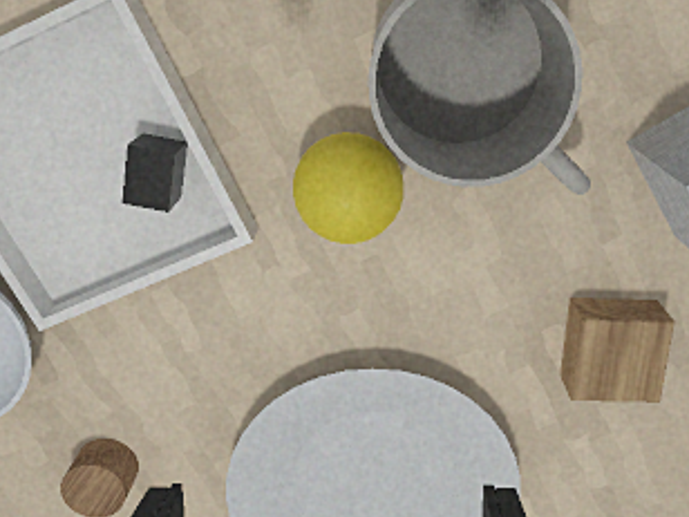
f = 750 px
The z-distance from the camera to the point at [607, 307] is 16 in.
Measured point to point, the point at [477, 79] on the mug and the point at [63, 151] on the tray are 9 in apart.
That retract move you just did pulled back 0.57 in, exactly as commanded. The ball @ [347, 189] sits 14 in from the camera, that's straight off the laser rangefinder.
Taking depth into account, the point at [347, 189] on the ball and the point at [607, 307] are 7 in apart.
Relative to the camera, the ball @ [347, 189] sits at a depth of 14 in.
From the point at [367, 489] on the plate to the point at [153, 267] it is 8 in.
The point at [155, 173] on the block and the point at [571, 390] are 10 in apart.
